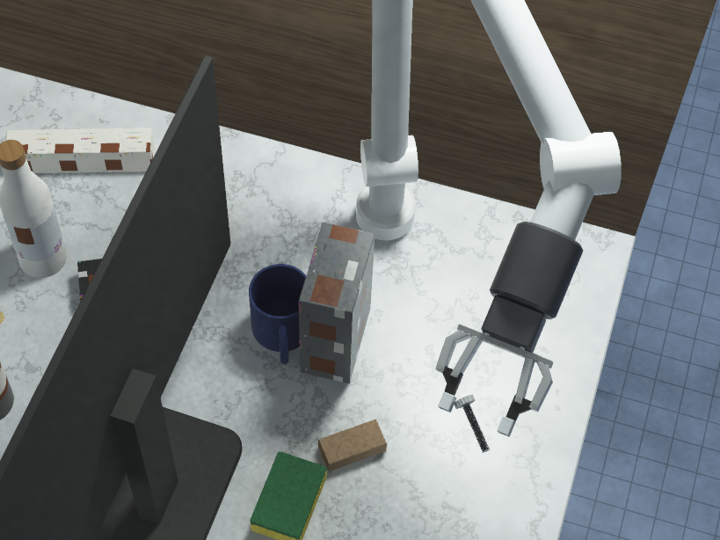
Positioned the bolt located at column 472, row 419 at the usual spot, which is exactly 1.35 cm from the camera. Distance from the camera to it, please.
1.35 cm can't be right. It looks like about 1.35 metres.
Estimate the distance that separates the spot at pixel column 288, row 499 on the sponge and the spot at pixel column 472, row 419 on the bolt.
Around 0.39 metres.
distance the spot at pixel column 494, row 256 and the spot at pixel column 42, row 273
Around 0.56 metres.
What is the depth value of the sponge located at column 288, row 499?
It's roughly 1.68 metres from the lens.
